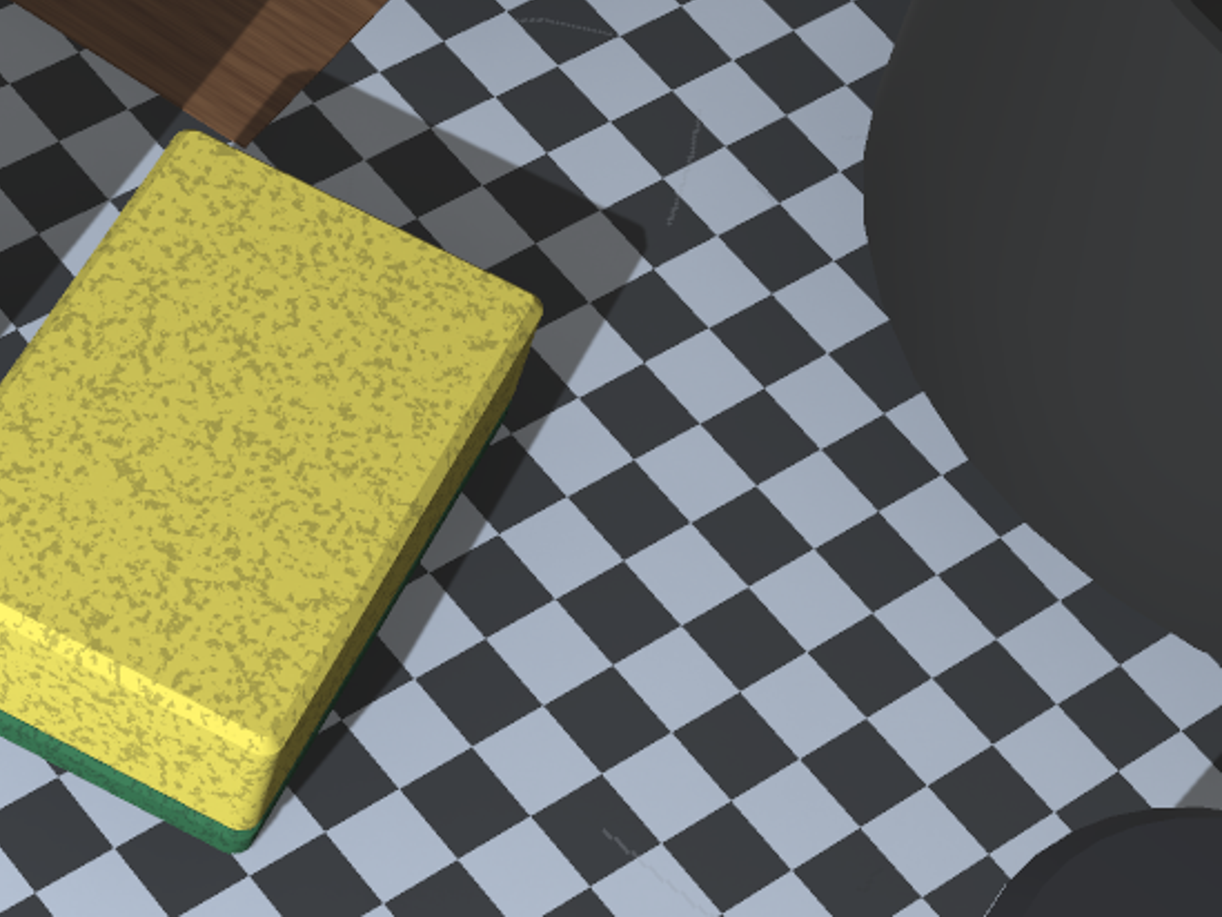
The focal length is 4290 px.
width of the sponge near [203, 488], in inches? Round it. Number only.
3

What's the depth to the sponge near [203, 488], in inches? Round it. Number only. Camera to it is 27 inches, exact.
27

